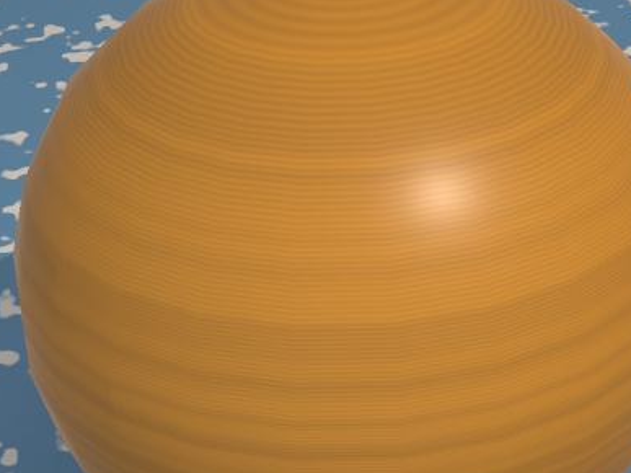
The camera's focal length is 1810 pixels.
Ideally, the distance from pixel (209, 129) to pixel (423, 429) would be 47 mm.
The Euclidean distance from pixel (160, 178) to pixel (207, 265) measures 11 mm.
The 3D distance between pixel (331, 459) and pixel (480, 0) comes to 52 mm.
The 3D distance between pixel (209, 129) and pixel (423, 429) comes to 37 mm.
